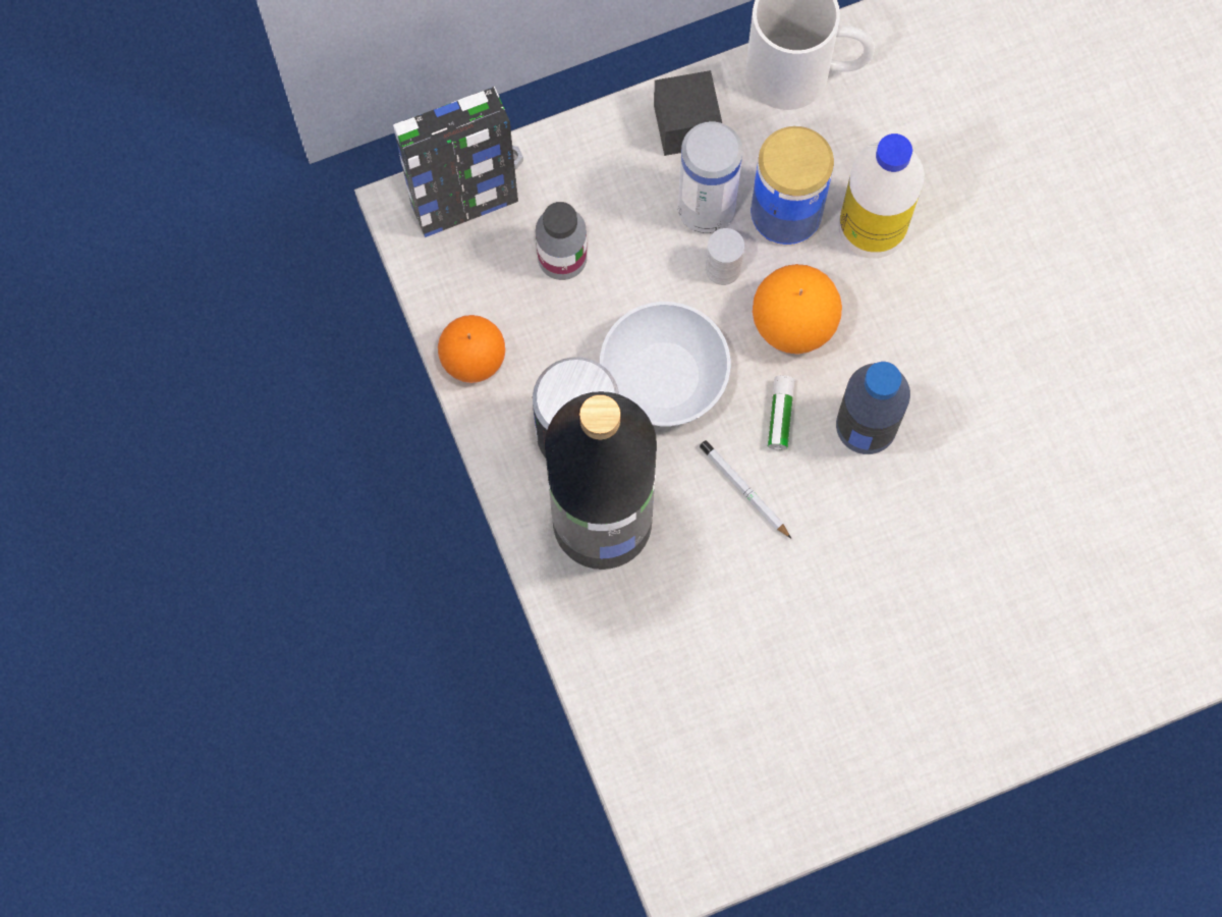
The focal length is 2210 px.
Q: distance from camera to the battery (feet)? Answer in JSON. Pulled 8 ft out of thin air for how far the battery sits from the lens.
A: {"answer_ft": 6.4}
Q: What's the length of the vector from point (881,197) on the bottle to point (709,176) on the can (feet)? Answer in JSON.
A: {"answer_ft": 0.5}
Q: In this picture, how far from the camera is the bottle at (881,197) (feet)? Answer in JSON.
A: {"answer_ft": 6.3}
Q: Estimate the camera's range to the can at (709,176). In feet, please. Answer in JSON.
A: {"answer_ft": 6.3}
